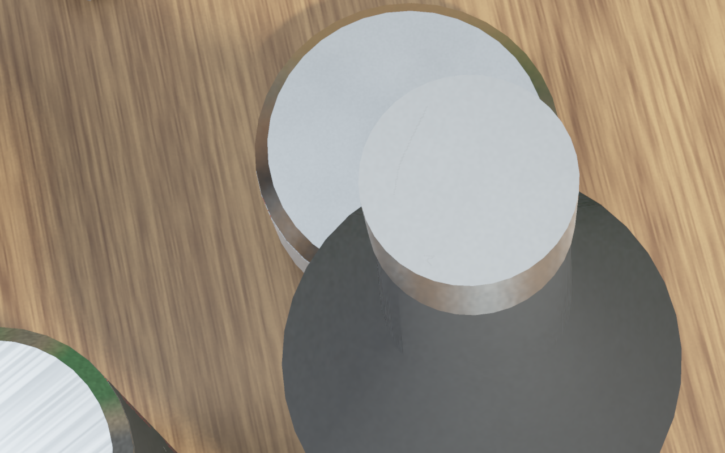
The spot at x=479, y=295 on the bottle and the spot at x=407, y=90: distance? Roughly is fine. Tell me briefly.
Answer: Roughly 29 cm in a straight line.
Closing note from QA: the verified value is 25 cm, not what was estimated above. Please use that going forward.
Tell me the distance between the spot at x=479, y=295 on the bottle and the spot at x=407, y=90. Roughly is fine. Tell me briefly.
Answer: 25 cm
